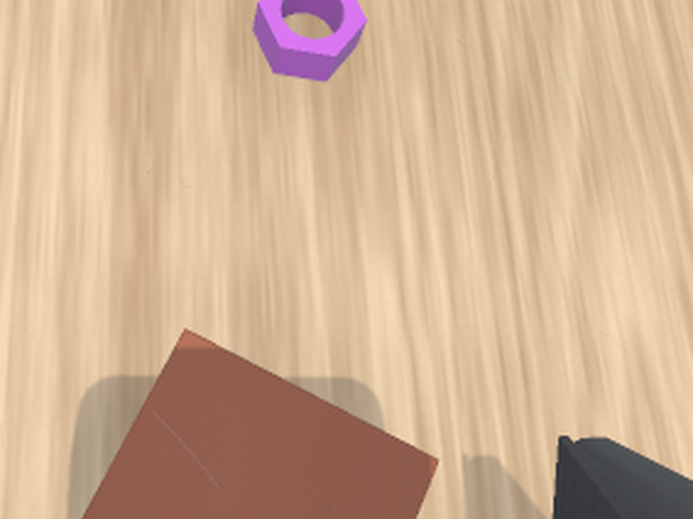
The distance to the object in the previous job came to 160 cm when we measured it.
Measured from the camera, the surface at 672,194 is 19.1 cm away.
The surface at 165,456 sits 11.5 cm from the camera.
